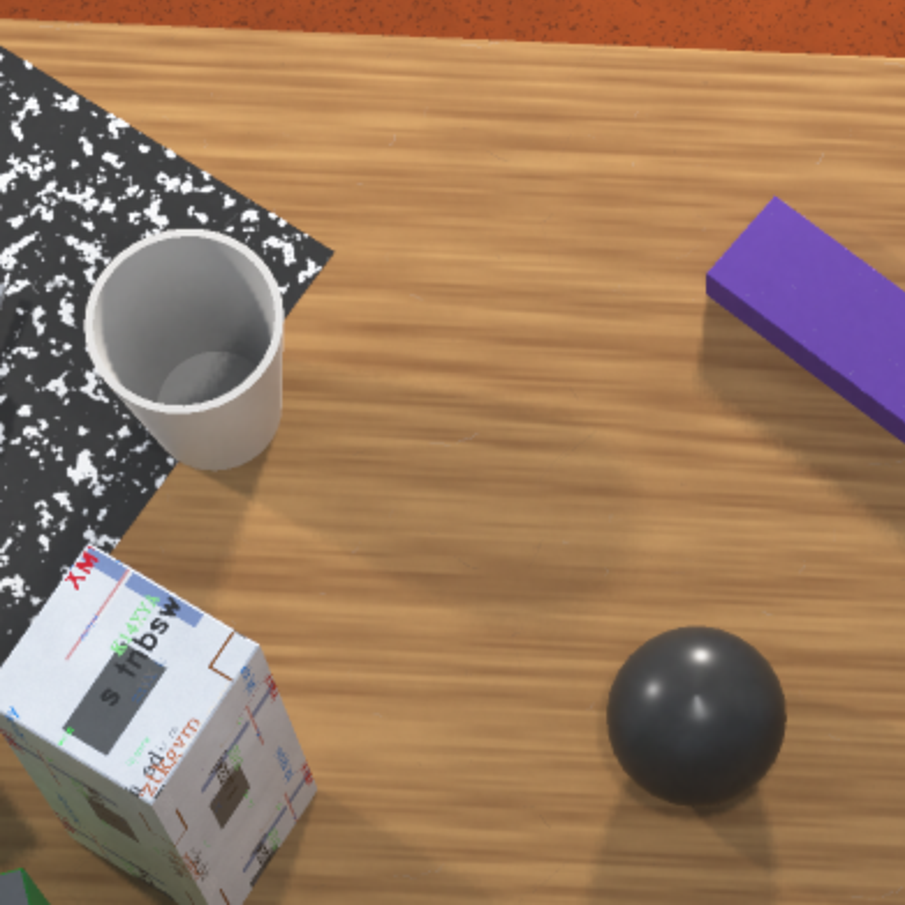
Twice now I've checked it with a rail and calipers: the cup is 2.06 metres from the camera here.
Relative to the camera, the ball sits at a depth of 1.91 metres.
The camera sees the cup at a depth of 2.06 metres.
